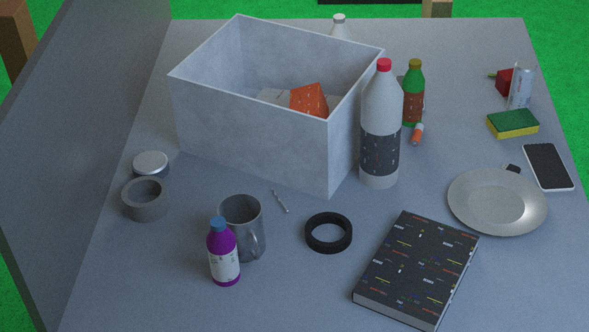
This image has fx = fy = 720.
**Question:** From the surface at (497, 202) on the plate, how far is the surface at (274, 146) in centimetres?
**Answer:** Somewhere around 50 cm.

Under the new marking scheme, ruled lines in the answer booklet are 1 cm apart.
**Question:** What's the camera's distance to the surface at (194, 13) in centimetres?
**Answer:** Roughly 366 cm from the viewpoint.

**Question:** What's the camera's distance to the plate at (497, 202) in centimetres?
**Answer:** Roughly 156 cm.

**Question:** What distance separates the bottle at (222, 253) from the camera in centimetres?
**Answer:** It's roughly 136 cm from the lens.

